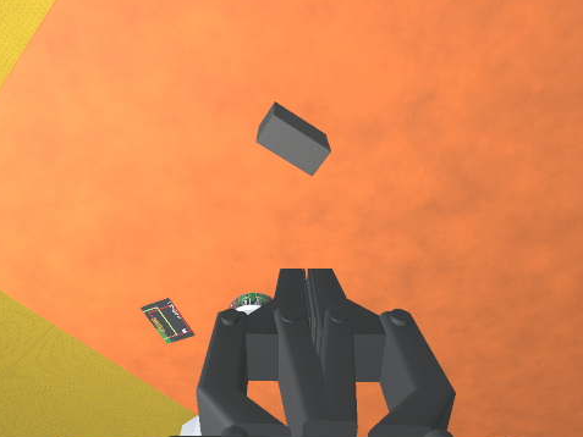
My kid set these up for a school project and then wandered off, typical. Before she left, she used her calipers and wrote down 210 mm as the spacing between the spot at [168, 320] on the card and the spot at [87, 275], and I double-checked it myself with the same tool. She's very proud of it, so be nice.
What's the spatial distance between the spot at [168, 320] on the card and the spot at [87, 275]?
210 mm.

